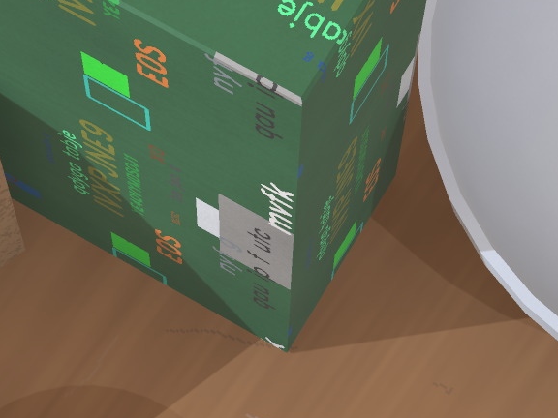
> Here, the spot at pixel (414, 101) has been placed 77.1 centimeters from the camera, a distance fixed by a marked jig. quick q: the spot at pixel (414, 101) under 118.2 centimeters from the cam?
yes
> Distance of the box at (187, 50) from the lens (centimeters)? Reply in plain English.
The depth is 54.9 centimeters.
